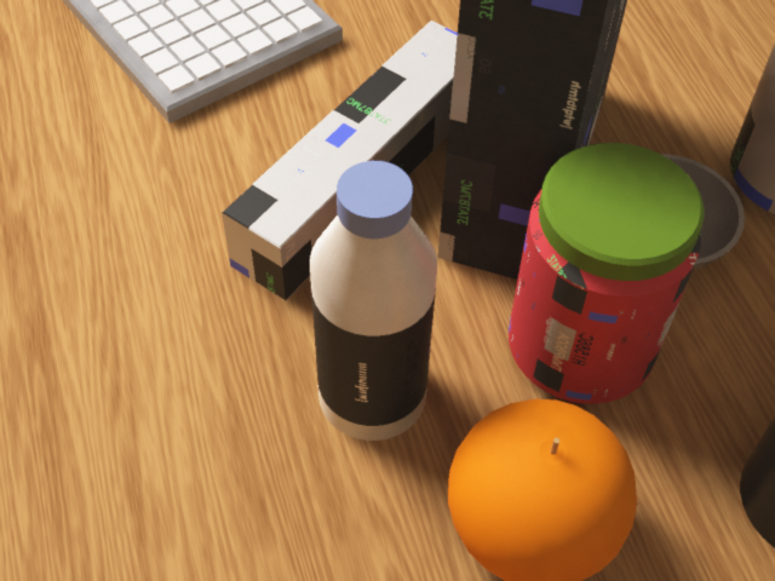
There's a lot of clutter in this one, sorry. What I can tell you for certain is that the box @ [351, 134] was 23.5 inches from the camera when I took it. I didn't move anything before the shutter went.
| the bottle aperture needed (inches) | 2 |
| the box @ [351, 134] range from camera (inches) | 23.5 |
